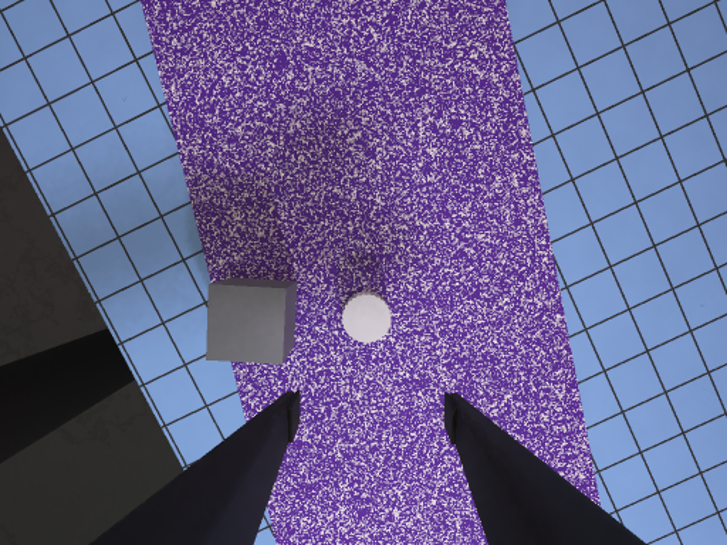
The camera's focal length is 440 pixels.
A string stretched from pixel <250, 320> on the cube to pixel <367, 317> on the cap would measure 90 mm.
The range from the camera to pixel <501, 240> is 368 mm.
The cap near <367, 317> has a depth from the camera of 349 mm.
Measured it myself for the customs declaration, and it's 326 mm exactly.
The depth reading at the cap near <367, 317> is 326 mm.
